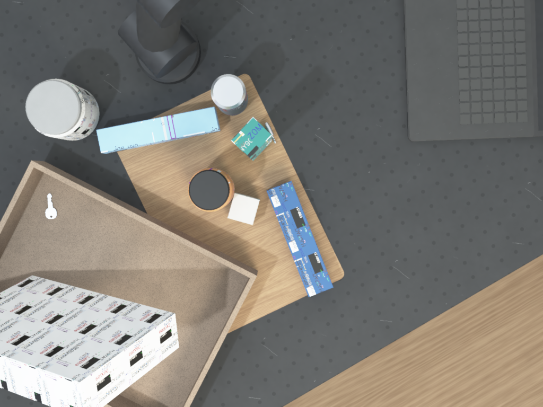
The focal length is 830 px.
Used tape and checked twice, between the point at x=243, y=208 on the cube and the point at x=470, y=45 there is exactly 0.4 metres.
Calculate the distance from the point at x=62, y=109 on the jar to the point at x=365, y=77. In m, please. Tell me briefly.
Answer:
0.4 metres
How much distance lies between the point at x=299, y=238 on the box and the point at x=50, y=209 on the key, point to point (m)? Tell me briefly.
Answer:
Straight line: 0.4 metres.
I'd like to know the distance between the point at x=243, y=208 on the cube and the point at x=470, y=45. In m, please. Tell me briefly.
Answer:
I get 0.4 metres.
